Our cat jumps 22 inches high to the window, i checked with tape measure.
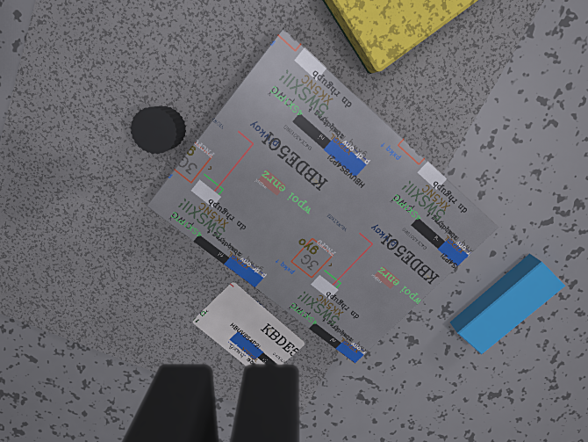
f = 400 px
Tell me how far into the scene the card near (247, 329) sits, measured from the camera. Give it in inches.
14 inches.
